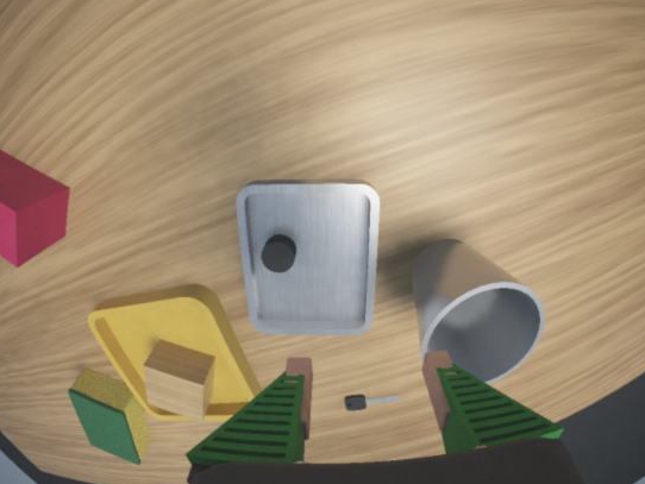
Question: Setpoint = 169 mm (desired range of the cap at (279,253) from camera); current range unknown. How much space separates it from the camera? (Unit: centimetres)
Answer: 20.6 centimeters

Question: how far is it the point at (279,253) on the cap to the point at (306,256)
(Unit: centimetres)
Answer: 2.2 centimeters

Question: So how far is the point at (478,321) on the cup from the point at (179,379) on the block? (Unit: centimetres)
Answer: 21.8 centimeters

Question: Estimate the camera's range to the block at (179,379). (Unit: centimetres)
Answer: 22.7 centimeters

